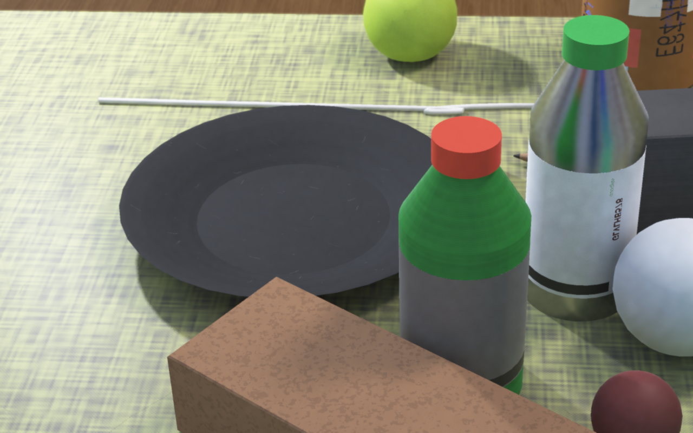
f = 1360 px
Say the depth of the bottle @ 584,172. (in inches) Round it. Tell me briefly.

It's roughly 25 inches from the lens.

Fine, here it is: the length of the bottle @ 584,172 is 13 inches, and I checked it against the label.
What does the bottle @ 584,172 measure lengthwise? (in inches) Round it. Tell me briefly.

13 inches.

